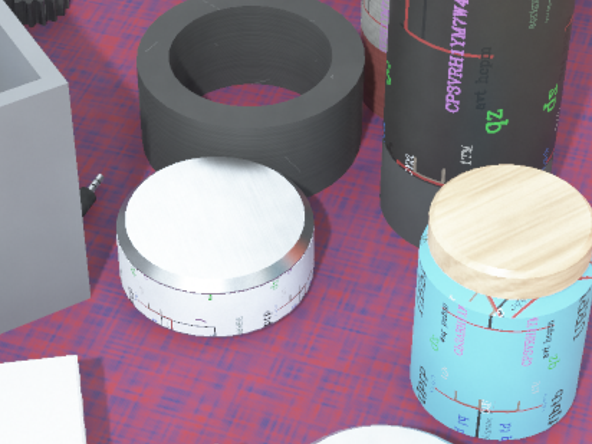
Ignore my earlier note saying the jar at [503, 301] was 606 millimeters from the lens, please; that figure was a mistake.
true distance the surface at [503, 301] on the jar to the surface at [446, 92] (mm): 109
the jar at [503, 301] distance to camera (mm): 644
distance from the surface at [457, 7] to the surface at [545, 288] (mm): 120
